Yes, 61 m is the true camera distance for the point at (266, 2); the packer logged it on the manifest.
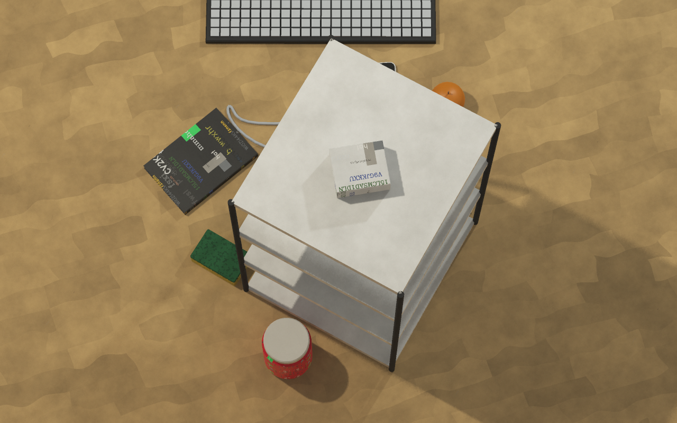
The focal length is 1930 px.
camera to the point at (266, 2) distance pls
That 61 m doesn't fit this picture. I'd estimate 3.65 m.
